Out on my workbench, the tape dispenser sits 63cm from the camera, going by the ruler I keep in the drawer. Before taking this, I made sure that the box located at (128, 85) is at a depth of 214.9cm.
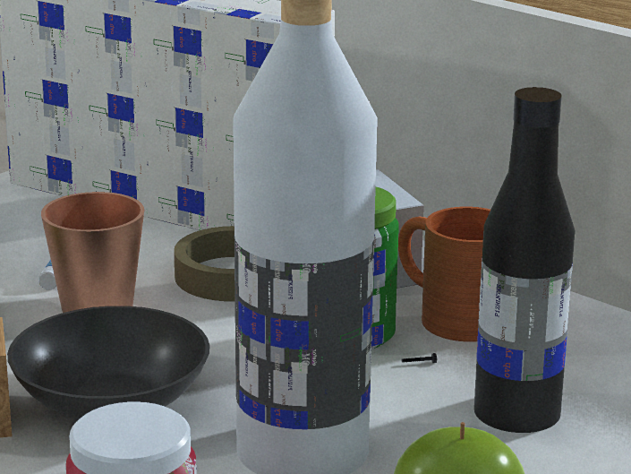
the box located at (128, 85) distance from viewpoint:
214.9cm
